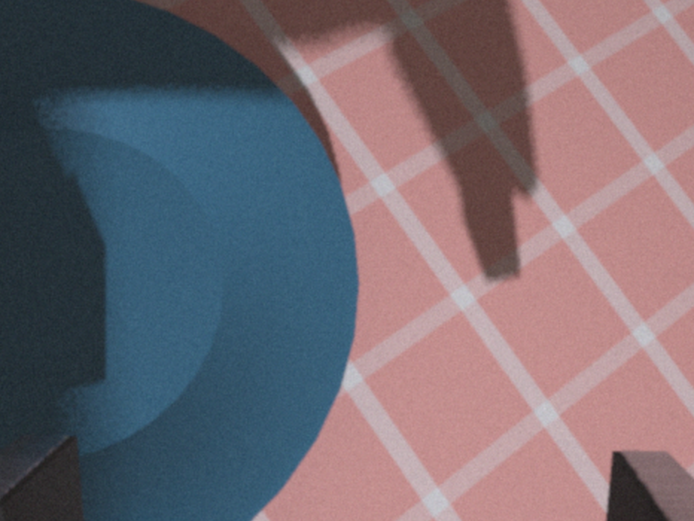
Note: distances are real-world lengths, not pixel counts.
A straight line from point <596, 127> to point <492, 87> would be 35 millimetres long.
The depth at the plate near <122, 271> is 177 millimetres.
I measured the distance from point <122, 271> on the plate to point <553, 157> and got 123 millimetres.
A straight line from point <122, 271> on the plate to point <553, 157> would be 123 millimetres long.
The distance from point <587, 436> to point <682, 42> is 132 millimetres.
